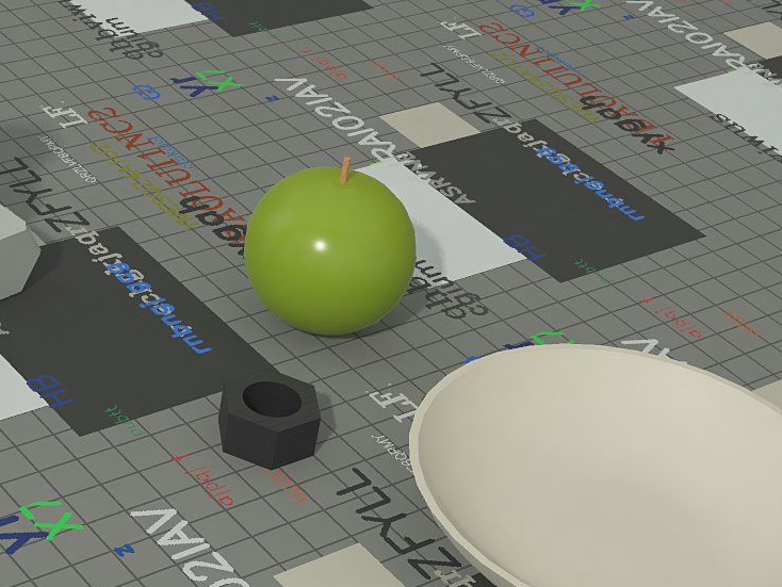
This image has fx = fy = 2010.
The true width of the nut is 0.034 metres.
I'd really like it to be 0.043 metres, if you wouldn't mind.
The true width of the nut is 0.034 metres.
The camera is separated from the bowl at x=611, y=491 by 0.698 metres.
